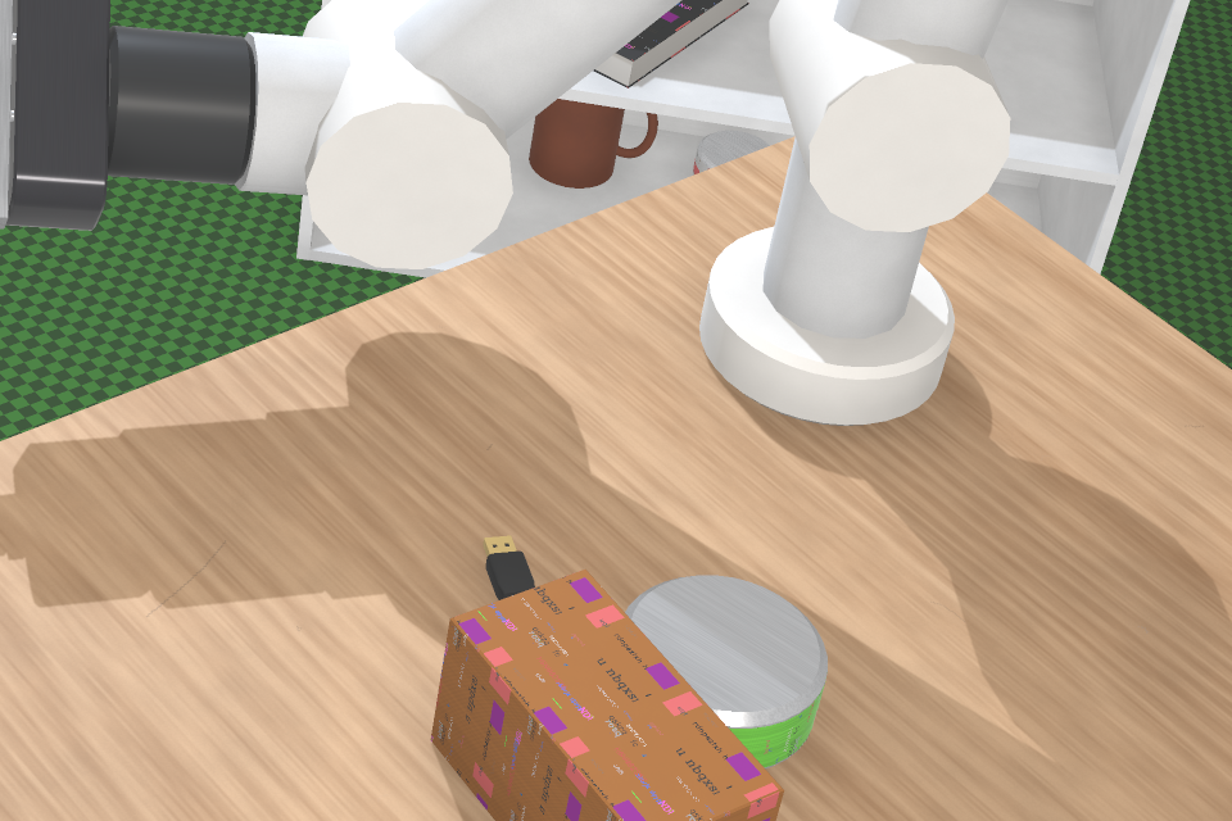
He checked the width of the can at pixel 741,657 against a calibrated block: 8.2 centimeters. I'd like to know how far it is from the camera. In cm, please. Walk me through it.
True size = 8.2 cm (from the question)
Edges: (682, 577), (812, 723)
Size in the image = √((812 − 682)² + (723 − 577)²) = 195 px
Focal length ≈ 2810 px
Depth = focal length × true size ÷ size in the image = 2810 × 8.2 ÷ 195 = 118.2 cm
